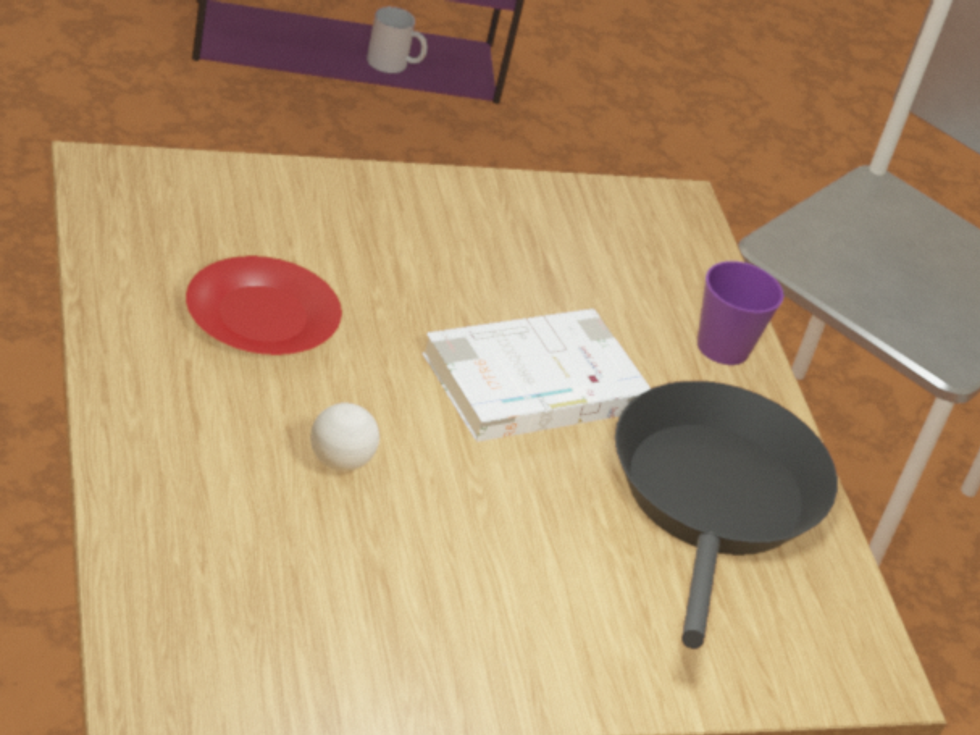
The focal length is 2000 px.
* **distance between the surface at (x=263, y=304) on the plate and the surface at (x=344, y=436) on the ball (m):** 0.27
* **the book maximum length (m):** 0.21
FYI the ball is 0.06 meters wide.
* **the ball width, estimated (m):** 0.06
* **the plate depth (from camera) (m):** 1.96
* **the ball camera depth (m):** 1.78
